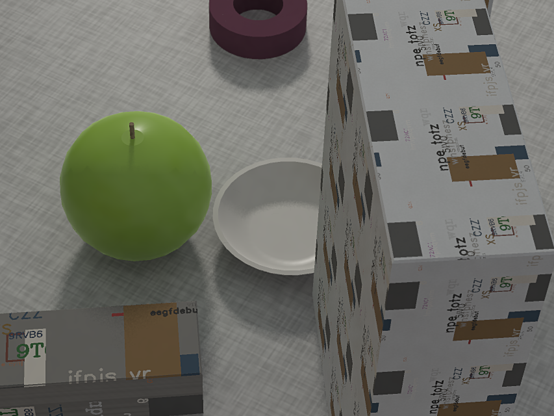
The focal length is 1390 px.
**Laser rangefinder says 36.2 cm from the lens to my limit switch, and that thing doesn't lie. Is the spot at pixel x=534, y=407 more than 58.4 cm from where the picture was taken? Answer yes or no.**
Yes

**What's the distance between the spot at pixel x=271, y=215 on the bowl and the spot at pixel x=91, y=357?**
15.4 cm

